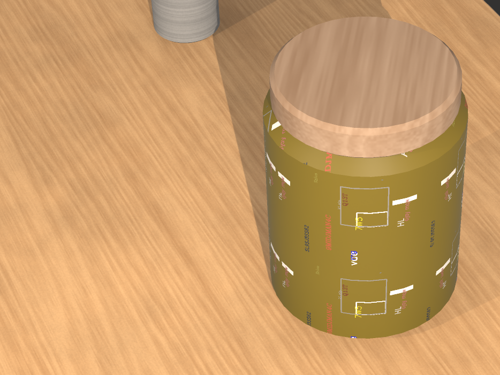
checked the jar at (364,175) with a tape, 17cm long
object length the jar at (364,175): 17cm
